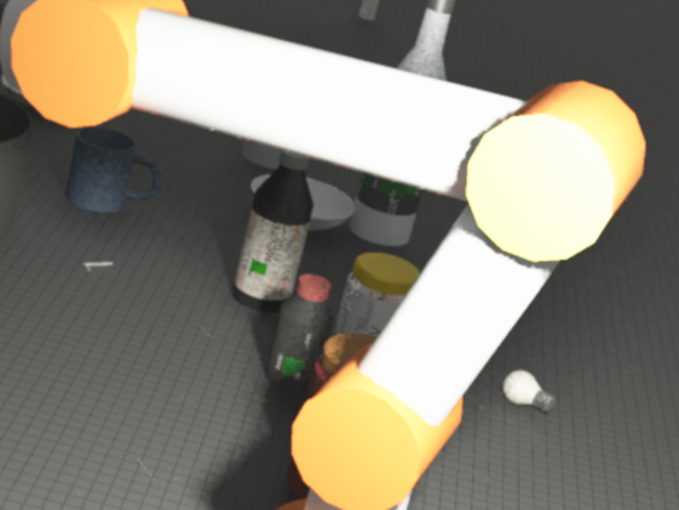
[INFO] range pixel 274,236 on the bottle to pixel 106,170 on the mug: 255 mm
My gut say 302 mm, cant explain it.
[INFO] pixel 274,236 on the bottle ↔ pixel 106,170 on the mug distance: 255 mm
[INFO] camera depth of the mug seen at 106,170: 1792 mm
